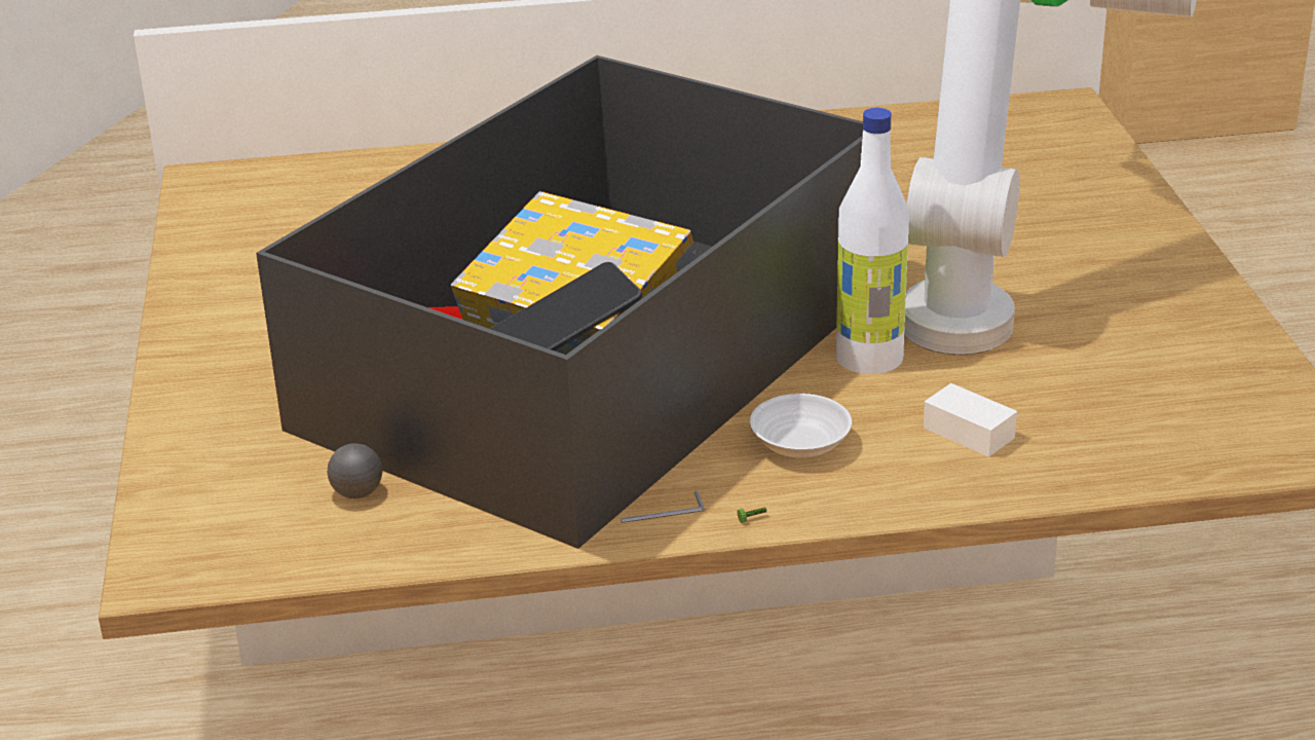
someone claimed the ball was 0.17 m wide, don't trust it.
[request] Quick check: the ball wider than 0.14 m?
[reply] No
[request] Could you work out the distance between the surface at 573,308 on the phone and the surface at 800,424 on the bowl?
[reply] 0.29 m
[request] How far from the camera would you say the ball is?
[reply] 2.09 m
